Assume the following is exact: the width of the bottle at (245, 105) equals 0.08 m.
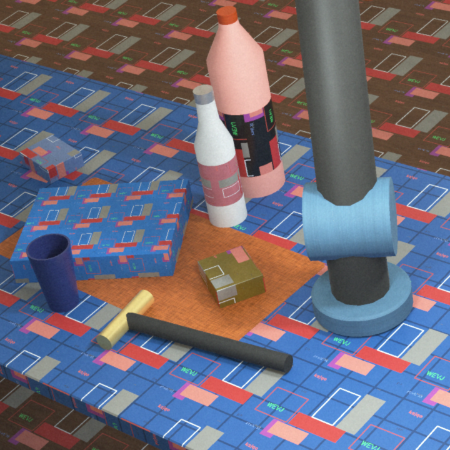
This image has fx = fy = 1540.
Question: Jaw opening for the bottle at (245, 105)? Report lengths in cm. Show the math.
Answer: True size ≈ 8.0 cm (your figure)
No estimate is needed, so the answer is 8.0 cm.
